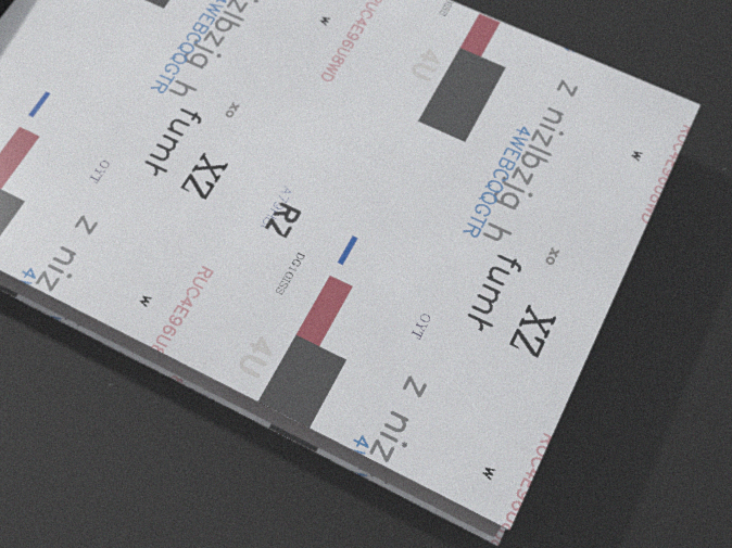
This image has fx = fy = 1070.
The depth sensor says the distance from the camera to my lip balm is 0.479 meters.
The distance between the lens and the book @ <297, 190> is 0.324 meters.
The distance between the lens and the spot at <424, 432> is 0.296 meters.
